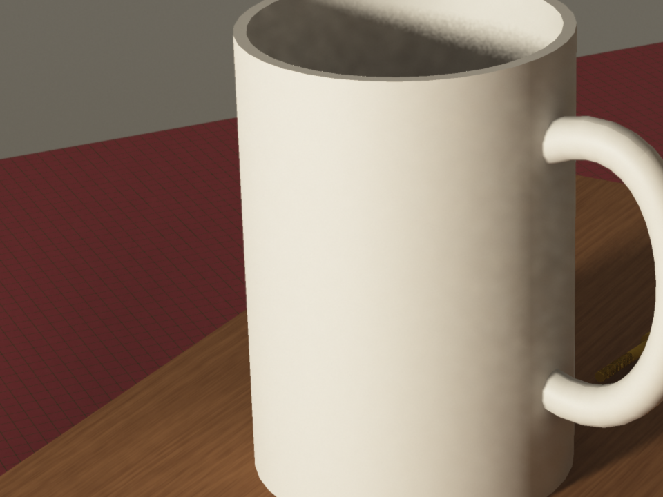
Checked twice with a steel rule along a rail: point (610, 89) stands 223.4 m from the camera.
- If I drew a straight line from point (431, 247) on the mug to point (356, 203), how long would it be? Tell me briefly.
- 0.8 in or so.
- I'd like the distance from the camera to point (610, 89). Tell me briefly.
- 223.4 m can't be right. It looks like about 223.4 in.
